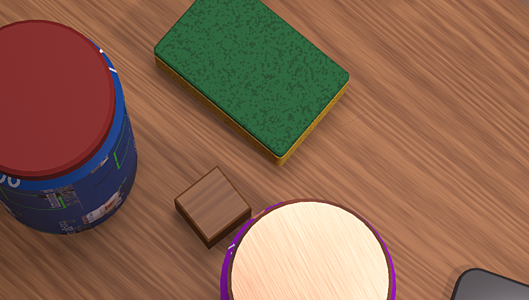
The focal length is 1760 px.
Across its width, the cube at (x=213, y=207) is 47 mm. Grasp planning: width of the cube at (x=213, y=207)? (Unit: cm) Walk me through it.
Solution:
True size ≈ 4.7 cm, as given
No estimate is needed, so the answer is 4.7 cm.
